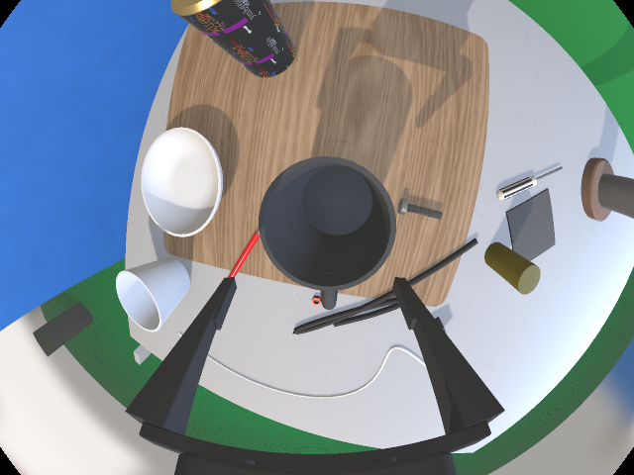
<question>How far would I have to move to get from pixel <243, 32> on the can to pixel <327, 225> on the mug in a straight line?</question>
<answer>About 18.3 centimetres.</answer>
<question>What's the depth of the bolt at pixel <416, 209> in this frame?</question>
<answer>Somewhere near 20.7 centimetres.</answer>
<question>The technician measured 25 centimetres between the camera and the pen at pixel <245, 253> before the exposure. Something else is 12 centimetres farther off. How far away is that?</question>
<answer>That would be 37 centimetres.</answer>
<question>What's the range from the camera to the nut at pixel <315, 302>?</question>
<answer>The depth is 26.2 centimetres.</answer>
